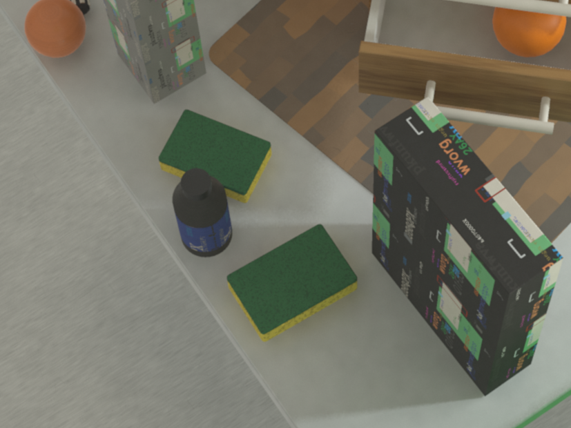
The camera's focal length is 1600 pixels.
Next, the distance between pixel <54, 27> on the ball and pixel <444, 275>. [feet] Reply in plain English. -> Pixel <54, 27> on the ball and pixel <444, 275> are 1.8 feet apart.
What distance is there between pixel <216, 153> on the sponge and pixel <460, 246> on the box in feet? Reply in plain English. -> The distance from pixel <216, 153> on the sponge to pixel <460, 246> on the box is 1.3 feet.
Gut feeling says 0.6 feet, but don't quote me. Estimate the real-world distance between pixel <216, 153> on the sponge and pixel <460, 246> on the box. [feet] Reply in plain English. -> Measured point to point, pixel <216, 153> on the sponge and pixel <460, 246> on the box are 1.3 feet apart.
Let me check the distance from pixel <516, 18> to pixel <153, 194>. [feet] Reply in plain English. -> A string stretched from pixel <516, 18> to pixel <153, 194> would measure 1.5 feet.
